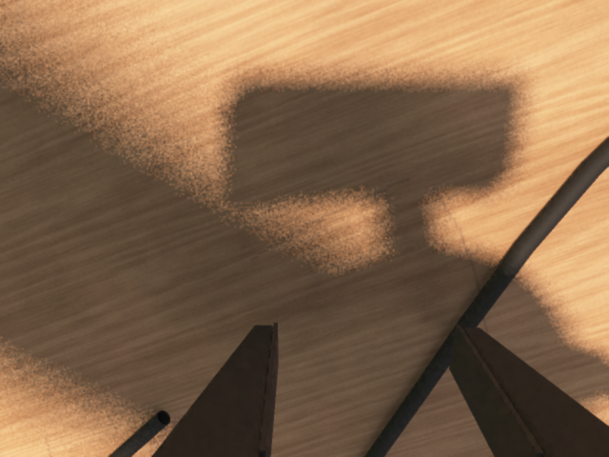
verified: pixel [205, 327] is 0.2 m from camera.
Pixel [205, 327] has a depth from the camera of 0.2 m.
